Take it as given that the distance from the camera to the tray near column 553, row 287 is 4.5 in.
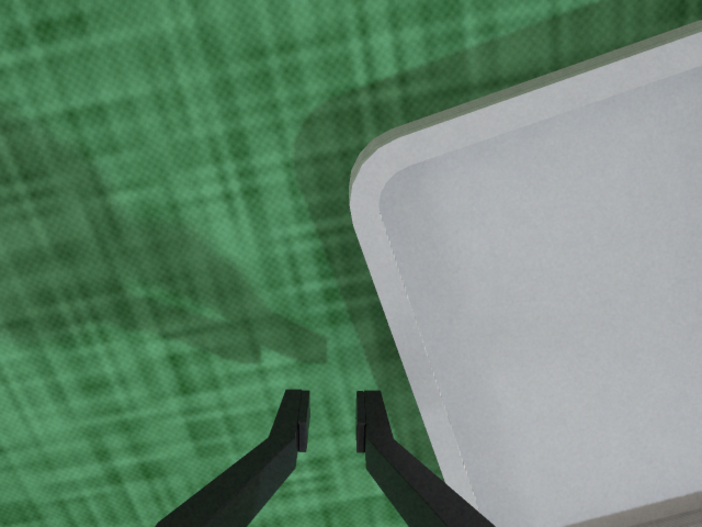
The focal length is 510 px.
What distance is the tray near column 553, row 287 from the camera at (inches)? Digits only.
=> 4.5
